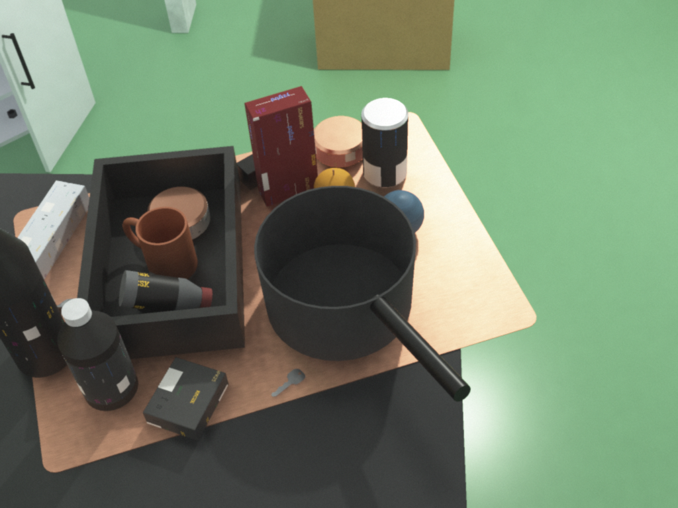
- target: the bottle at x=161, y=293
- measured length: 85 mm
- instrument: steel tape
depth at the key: 809 mm
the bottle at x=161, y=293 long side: 85 mm
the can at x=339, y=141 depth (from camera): 977 mm
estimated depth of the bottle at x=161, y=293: 808 mm
